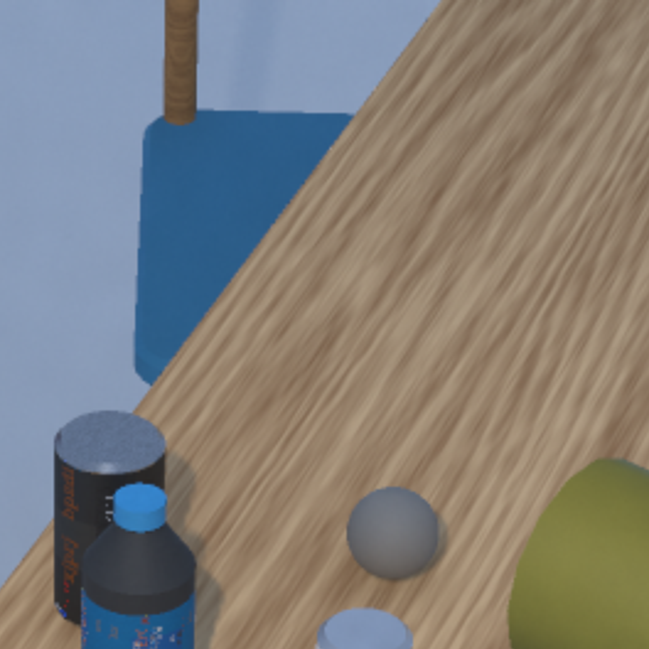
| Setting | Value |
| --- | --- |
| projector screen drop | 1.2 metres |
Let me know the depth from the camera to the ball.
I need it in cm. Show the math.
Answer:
Actual size ≈ 5.5 cm
Opposite edges: (347, 533), (438, 533)
Size in the image = 438 − 347 = 91 px
Focal length ≈ 4300 px
Distance = focal length × actual size / size in the image = 4300 × 5.5 / 91 = 259.9 cm
